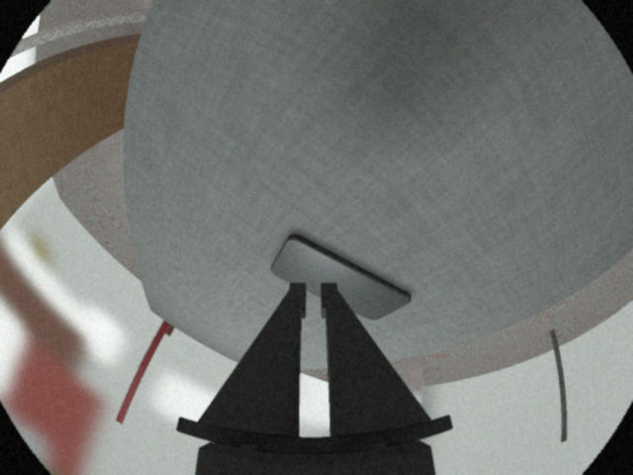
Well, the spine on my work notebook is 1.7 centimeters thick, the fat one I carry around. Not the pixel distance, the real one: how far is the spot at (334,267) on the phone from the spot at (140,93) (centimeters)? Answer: Approximately 25.6 centimeters.
